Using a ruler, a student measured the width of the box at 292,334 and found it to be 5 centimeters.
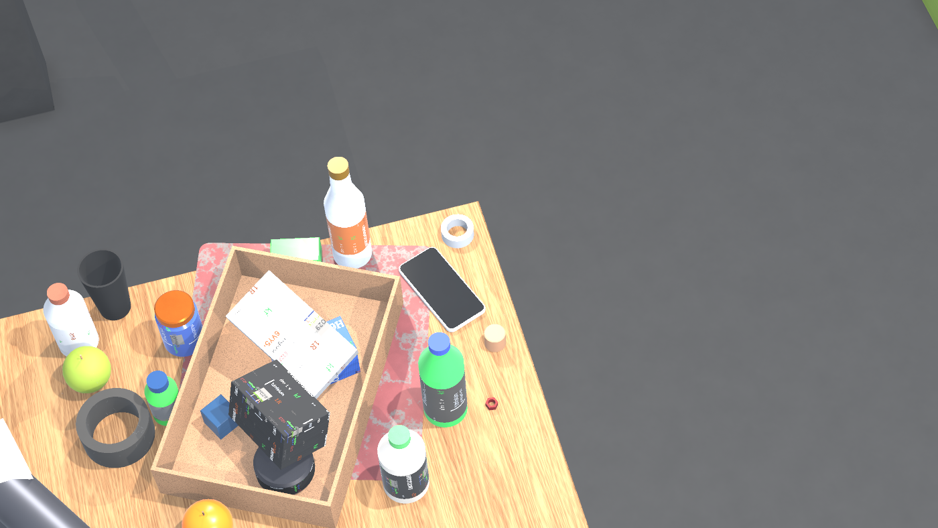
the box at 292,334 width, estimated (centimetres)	5
